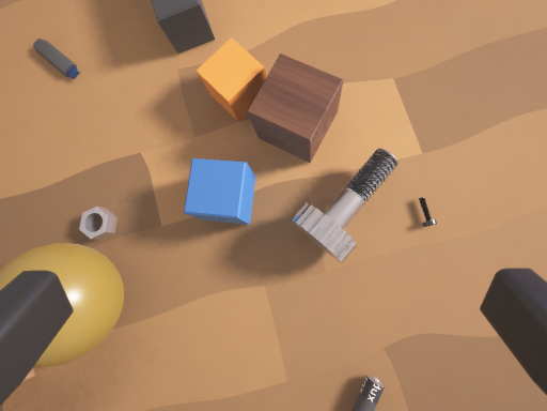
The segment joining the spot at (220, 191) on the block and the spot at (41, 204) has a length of 149 mm.
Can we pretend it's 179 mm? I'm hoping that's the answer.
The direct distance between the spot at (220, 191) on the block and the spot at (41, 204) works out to 149 mm.
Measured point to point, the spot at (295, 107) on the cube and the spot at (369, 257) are 101 mm apart.
